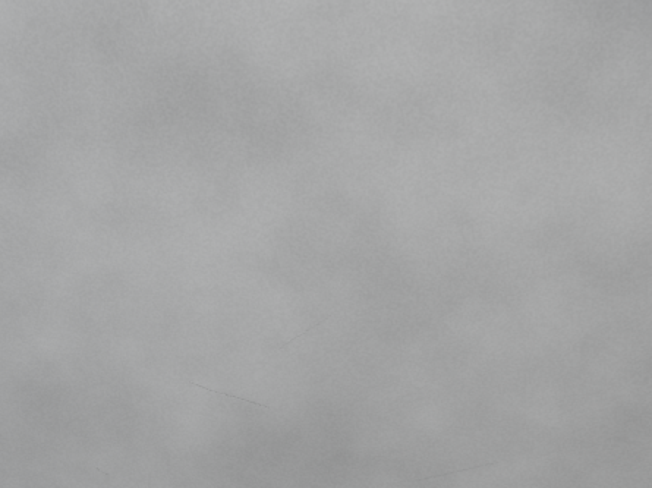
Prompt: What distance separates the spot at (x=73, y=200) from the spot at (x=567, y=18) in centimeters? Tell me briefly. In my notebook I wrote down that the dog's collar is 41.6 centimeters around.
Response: About 12.2 centimeters, straight-line.

